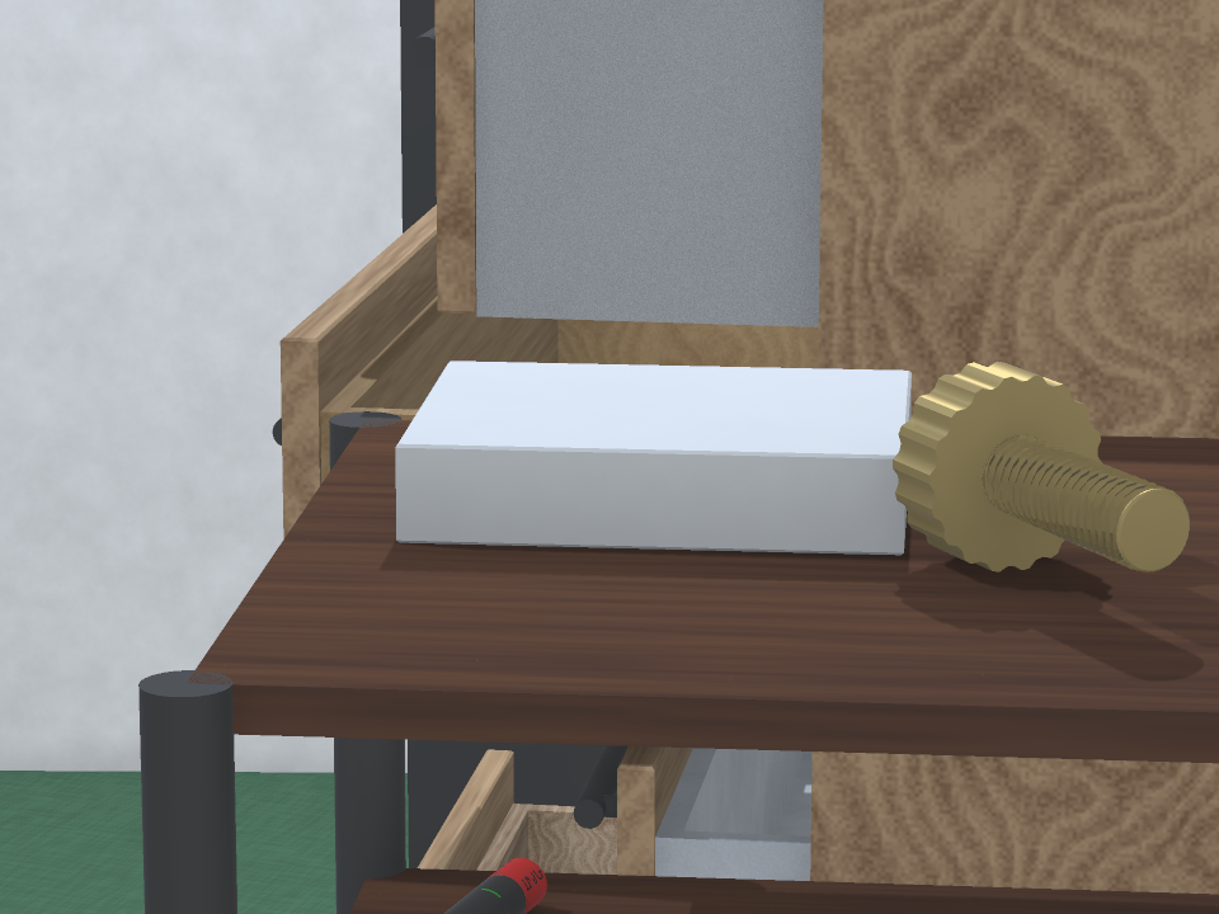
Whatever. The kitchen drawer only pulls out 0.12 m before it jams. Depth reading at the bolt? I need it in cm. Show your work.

Real span ≈ 4.2 cm
Edge pixels: (1013, 565), (1074, 400)
Span in the image = √((1074 − 1013)² + (565 − 400)²) = 176 px
Focal length ≈ 3910 px
Depth = focal length × real span / span in the image = 3910 × 4.2 / 176 = 93.3 cm
